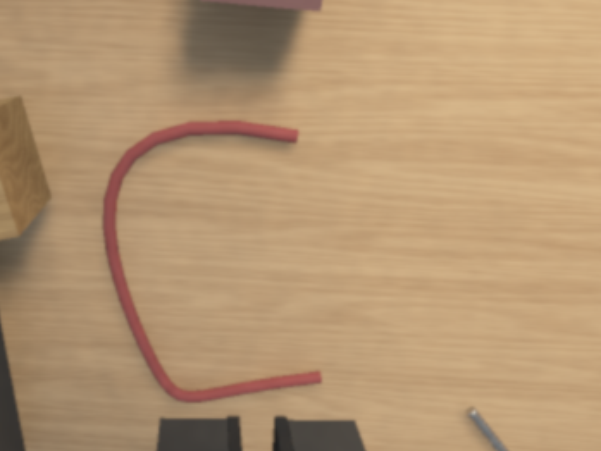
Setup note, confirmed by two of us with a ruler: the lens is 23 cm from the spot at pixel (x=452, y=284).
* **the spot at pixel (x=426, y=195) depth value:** 22 cm.
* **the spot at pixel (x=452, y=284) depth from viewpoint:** 23 cm.
